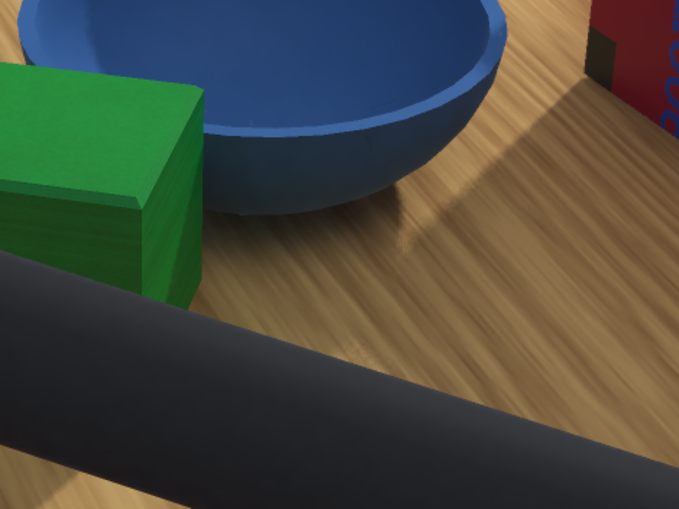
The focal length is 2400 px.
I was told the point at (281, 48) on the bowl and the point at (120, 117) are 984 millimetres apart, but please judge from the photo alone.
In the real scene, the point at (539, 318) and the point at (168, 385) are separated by 135 millimetres, point to point.
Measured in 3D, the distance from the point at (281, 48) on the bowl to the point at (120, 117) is 93 millimetres.
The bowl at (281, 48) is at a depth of 457 millimetres.
